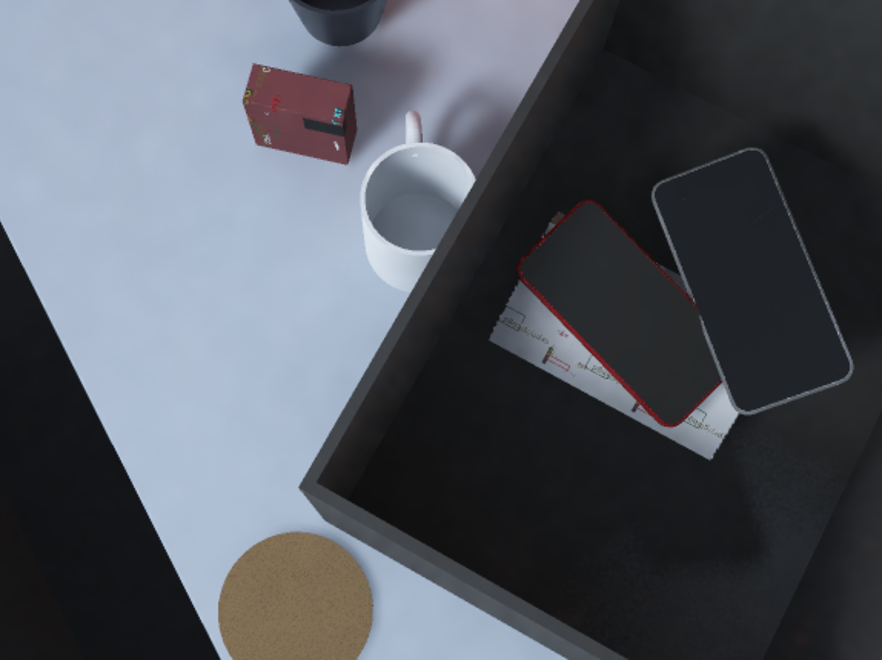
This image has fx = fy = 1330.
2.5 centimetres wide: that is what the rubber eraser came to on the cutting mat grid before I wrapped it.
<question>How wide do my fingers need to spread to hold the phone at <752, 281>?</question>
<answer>7.4 centimetres</answer>
